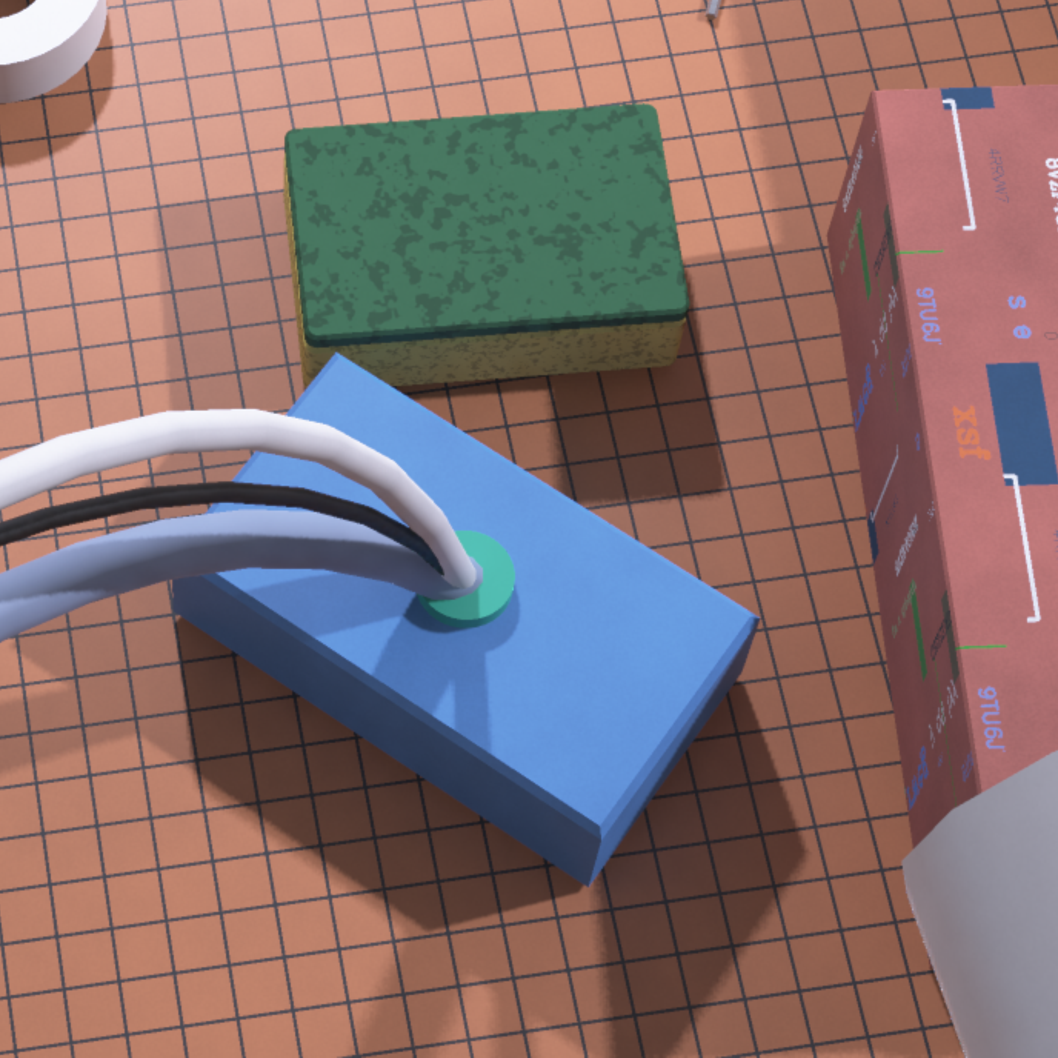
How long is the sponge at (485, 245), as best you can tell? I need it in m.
0.101 metres
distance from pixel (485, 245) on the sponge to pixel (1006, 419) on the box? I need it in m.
0.145 metres
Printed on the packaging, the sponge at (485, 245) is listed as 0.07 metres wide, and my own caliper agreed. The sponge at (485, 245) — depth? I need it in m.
0.843 metres
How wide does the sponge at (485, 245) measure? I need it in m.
0.07 metres
